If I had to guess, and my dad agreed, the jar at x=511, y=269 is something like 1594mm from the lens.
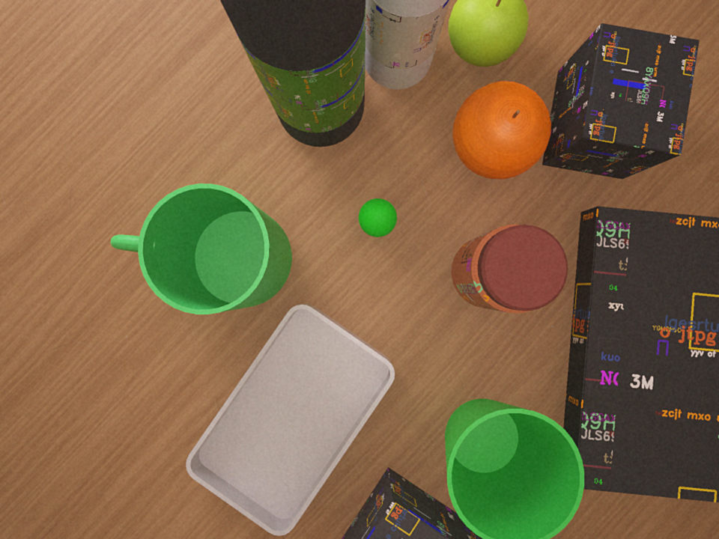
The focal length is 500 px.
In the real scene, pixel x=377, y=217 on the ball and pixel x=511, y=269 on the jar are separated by 118mm, point to point.
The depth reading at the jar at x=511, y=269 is 319mm.
